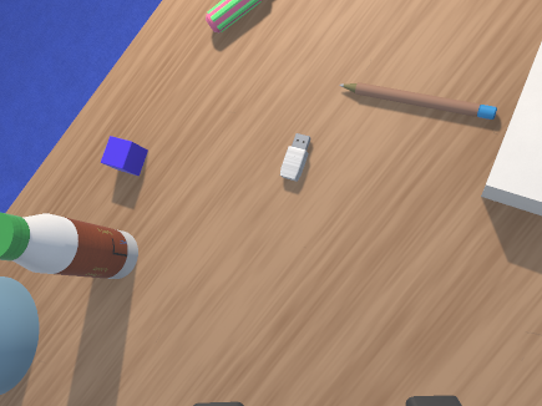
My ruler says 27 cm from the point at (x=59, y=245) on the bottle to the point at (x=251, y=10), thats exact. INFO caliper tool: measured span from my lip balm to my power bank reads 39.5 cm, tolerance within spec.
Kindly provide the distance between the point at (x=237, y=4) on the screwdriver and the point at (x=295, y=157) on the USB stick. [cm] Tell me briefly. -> I get 15.6 cm.
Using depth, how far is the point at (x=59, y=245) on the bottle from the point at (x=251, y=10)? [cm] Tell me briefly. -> The stated value is 27 cm.
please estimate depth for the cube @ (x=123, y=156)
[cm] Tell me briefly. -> That's 42 cm.
